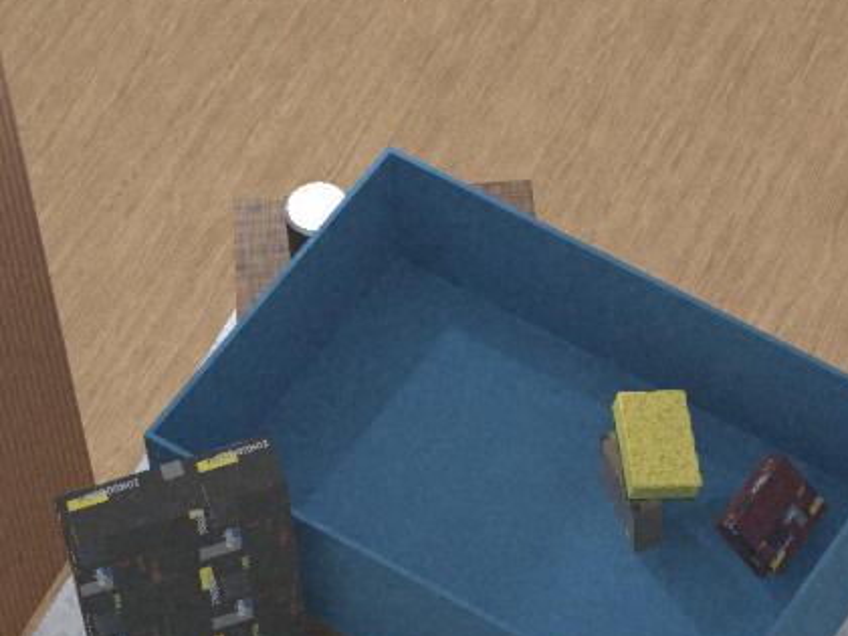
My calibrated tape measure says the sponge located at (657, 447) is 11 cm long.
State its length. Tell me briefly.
11 cm end to end.

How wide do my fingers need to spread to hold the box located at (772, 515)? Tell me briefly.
8 cm wide.

